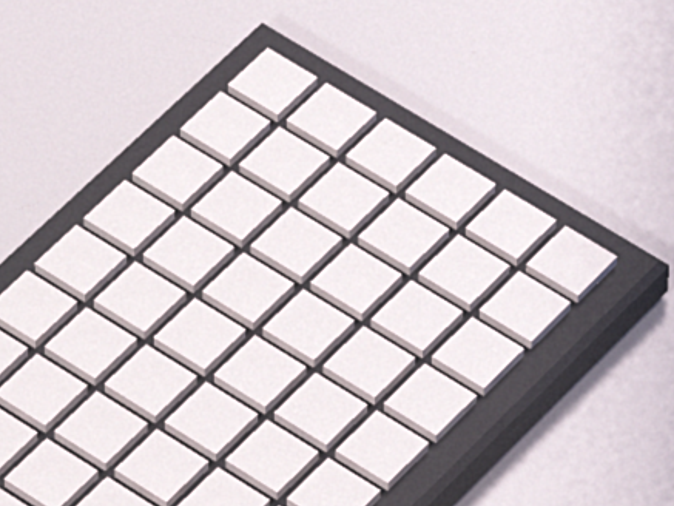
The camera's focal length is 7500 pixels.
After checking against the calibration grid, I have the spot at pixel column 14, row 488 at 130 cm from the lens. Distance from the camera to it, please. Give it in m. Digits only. 1.3
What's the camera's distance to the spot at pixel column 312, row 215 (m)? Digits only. 1.34
